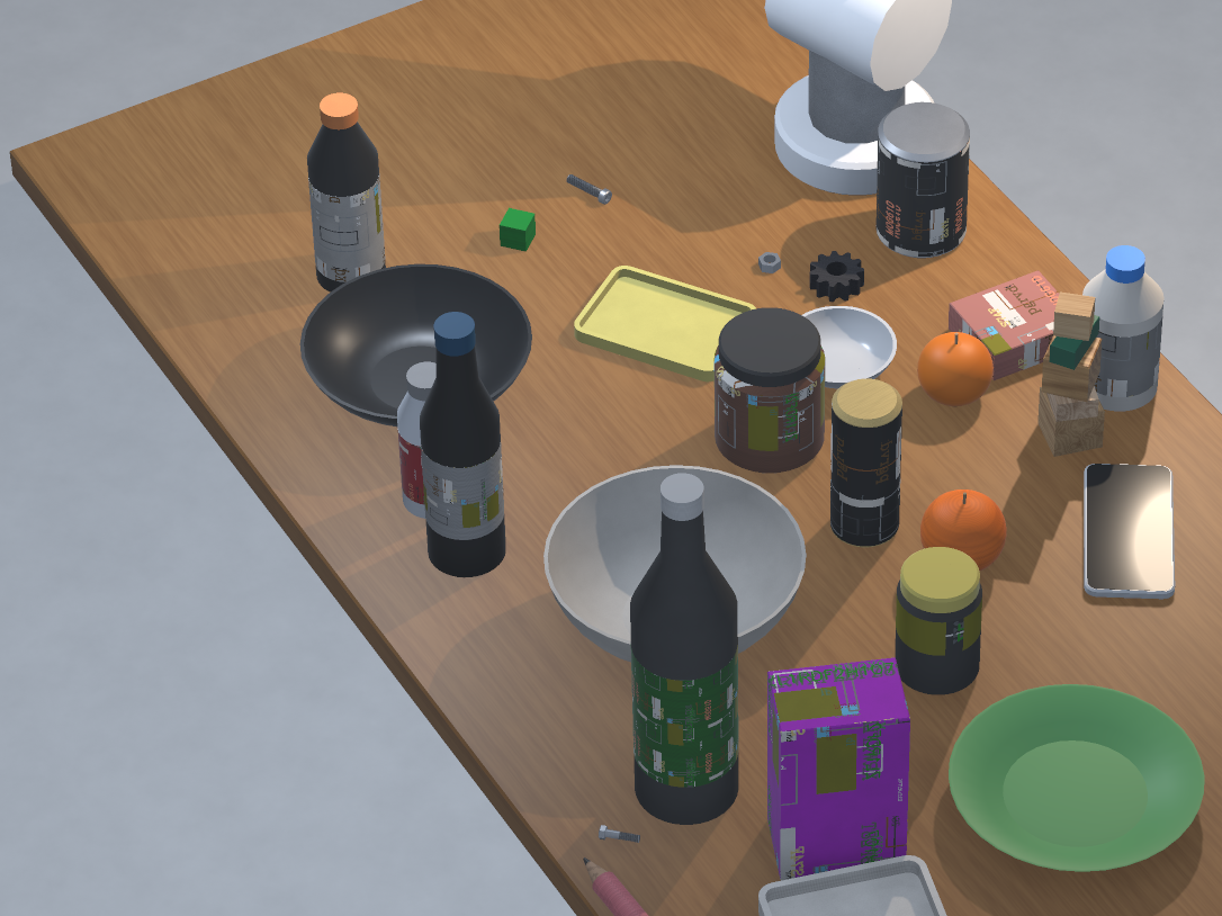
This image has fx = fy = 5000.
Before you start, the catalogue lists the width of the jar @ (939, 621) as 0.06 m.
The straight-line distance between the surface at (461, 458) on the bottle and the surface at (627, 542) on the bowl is 0.16 m.
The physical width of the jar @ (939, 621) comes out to 0.06 m.
